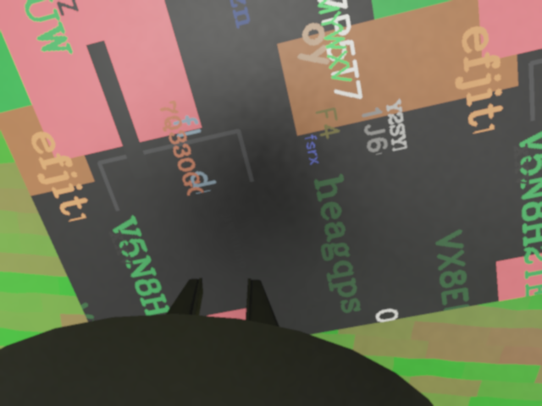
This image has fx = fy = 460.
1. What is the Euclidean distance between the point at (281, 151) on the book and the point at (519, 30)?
Around 83 millimetres.
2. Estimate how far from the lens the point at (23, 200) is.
Around 189 millimetres.
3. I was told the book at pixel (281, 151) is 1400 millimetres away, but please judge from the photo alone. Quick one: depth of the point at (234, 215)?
Around 168 millimetres.
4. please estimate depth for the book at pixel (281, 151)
Around 159 millimetres.
